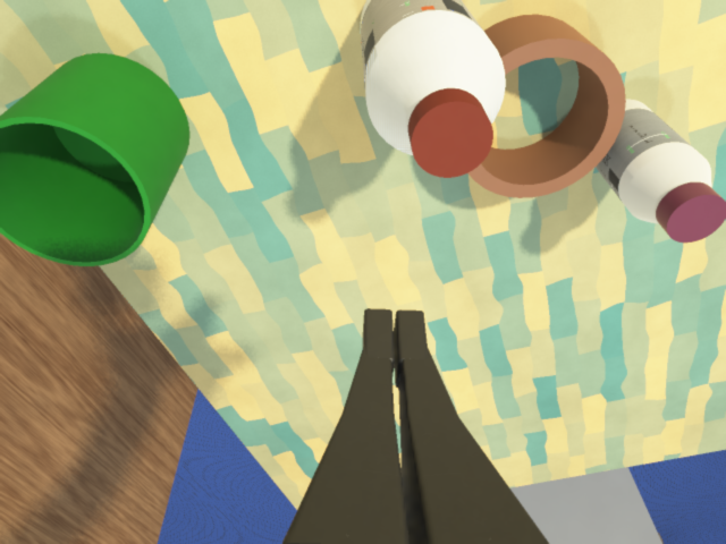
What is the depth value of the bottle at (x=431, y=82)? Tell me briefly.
The distance between the lens and the bottle at (x=431, y=82) is 201 mm.
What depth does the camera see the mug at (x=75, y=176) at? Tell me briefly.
The distance from the camera to the mug at (x=75, y=176) is 345 mm.
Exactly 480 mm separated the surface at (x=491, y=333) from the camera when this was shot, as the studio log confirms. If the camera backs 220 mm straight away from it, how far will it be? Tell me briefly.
That would be 700 mm.
